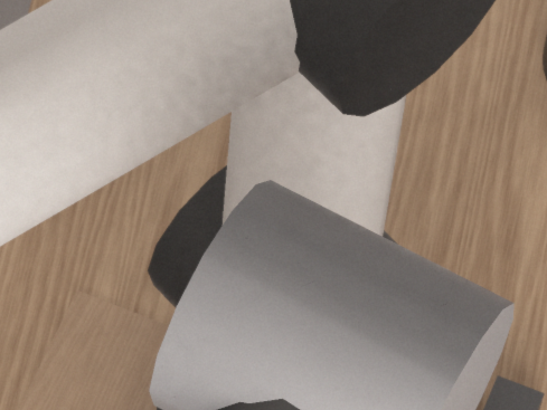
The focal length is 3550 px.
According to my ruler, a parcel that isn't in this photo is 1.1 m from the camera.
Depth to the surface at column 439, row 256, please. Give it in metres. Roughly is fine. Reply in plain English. I'd estimate 2.1 m.
